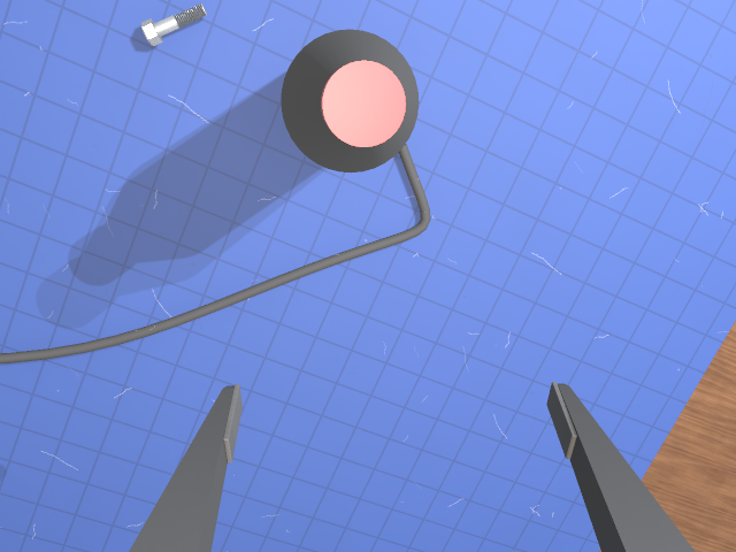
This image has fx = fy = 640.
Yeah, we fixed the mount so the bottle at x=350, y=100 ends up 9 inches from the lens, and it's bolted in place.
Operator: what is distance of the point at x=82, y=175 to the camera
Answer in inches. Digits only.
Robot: 15.9
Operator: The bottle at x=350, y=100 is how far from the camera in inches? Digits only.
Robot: 9
